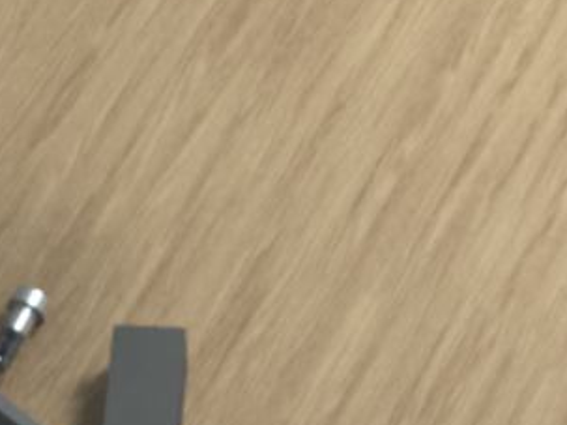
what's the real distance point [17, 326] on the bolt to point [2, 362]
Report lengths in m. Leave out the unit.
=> 0.03
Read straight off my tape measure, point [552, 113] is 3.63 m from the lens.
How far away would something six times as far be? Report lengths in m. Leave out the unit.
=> 21.78
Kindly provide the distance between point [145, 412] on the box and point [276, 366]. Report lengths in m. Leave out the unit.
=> 0.13
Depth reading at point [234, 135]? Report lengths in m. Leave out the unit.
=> 3.62
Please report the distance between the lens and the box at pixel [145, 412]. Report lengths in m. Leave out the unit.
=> 3.41
